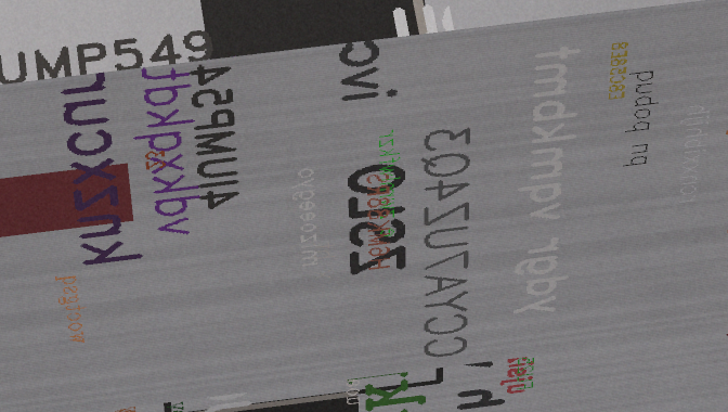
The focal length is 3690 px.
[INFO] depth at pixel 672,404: 0.837 metres.
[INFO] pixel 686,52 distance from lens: 0.735 metres.
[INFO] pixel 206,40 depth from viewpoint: 0.72 metres.
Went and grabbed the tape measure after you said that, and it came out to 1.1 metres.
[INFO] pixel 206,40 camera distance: 1.1 metres.
